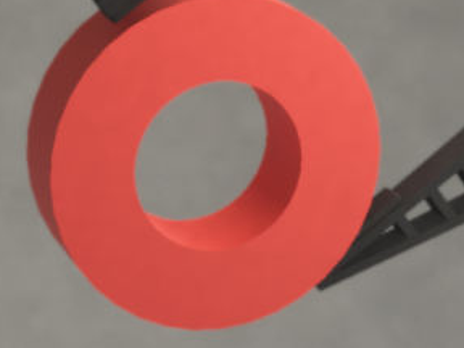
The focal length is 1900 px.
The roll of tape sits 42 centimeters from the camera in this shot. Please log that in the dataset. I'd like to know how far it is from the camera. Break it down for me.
Depth = 42.0 cm (from the question)
No estimate is needed, so the answer is 42.0 cm.
